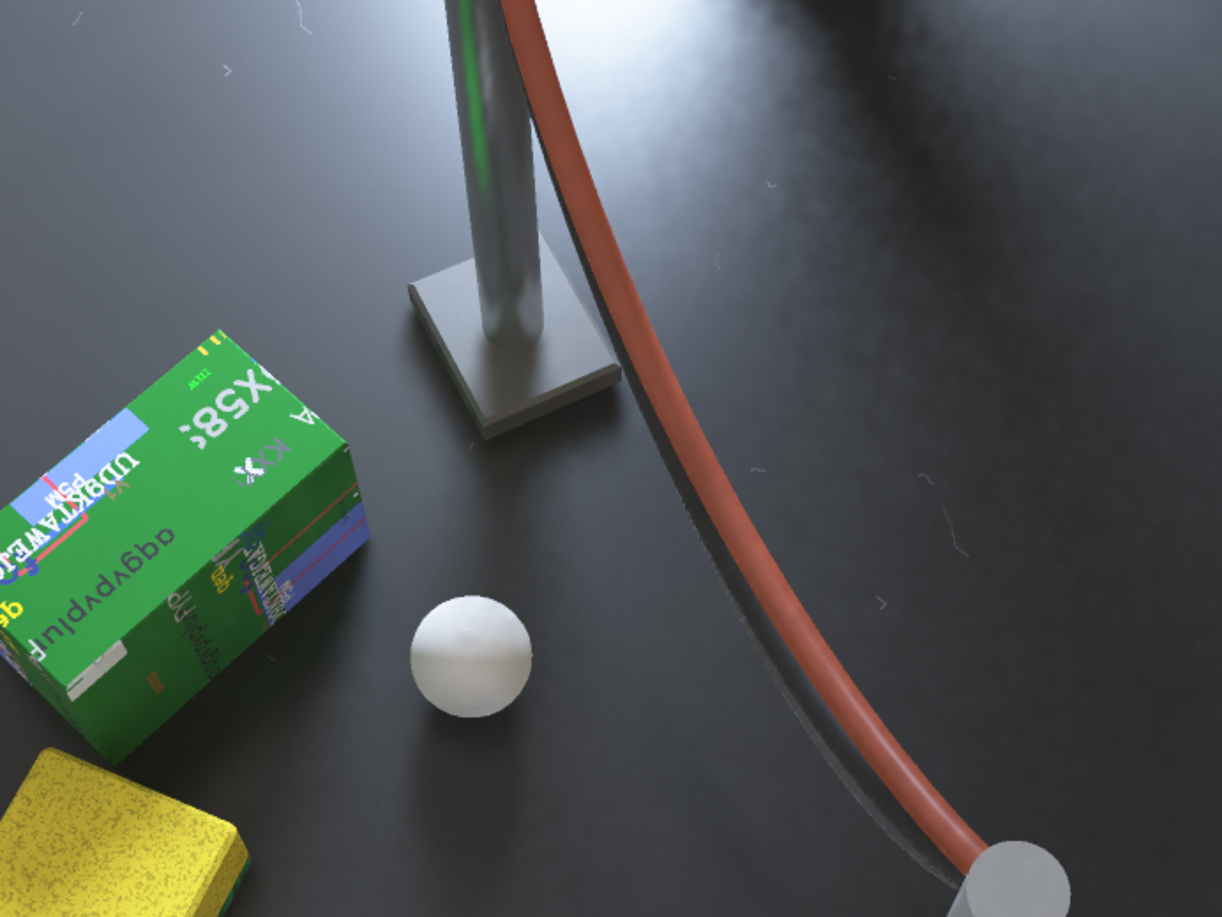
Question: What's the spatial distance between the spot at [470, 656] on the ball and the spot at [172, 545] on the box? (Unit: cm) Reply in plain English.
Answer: The segment joining the spot at [470, 656] on the ball and the spot at [172, 545] on the box has a length of 10.7 centimetres.

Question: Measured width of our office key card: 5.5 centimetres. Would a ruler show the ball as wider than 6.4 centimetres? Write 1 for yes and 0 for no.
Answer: 0

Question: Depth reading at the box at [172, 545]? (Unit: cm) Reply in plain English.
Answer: The z-distance from the camera to the box at [172, 545] is 73.3 centimetres.

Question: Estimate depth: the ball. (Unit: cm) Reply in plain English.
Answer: The ball sits 75.8 centimetres from the camera.

